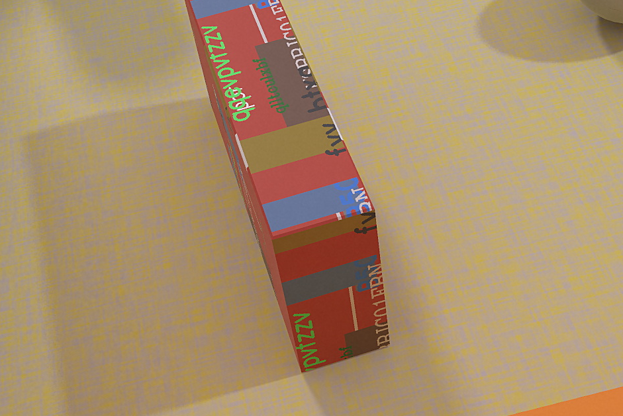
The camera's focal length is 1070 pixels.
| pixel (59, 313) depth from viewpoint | 465 millimeters |
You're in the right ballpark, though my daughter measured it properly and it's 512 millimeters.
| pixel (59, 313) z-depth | 512 millimeters |
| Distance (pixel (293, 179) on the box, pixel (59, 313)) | 156 millimeters |
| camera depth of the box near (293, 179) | 425 millimeters |
